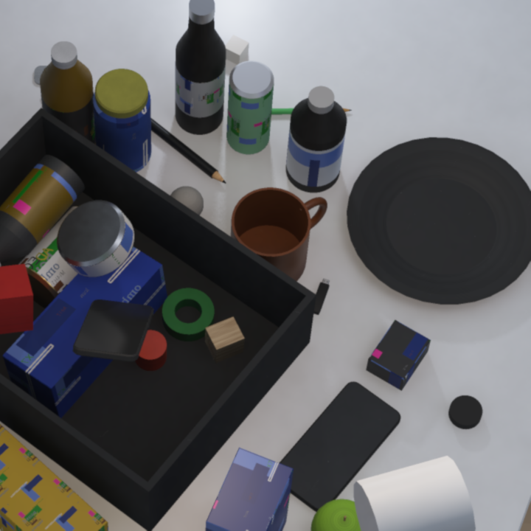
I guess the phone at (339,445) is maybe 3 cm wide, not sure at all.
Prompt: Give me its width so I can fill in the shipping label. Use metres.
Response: approx. 0.07 m

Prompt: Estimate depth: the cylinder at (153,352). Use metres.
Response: approx. 2.32 m

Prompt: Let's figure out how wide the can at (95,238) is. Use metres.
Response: approx. 0.08 m

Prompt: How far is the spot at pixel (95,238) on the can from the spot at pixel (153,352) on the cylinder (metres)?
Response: approx. 0.15 m

